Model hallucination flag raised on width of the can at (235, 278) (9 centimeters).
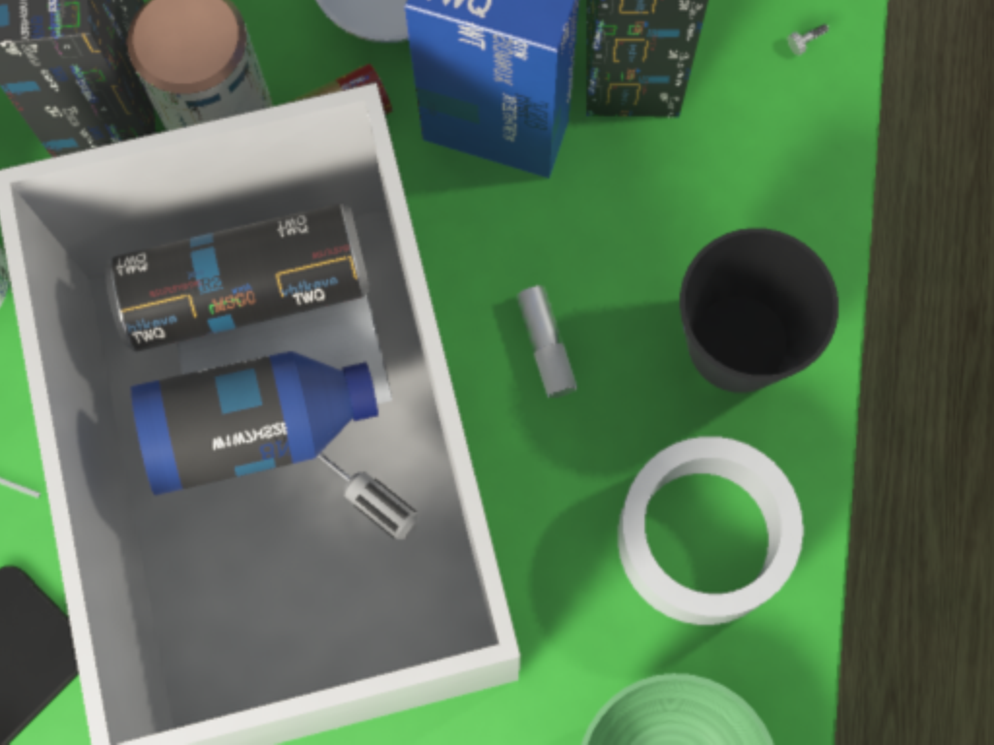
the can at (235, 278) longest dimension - 13.3 centimeters
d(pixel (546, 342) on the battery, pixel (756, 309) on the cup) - 13 centimeters
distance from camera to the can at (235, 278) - 87.7 centimeters
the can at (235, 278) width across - 5 centimeters
